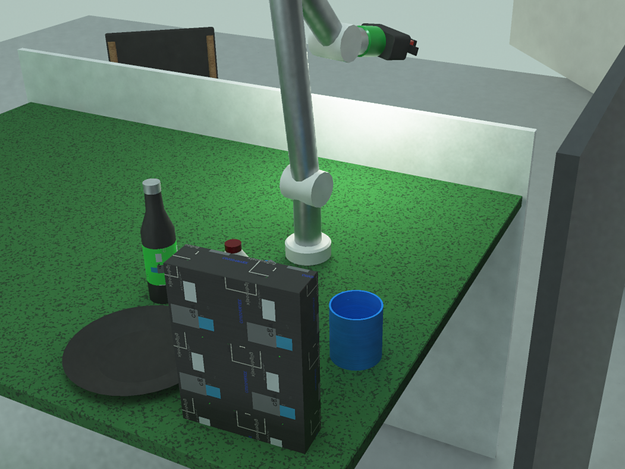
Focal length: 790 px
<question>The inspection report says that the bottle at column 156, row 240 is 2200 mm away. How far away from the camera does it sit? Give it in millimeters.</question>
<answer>2200 mm, going by the figure you gave.</answer>
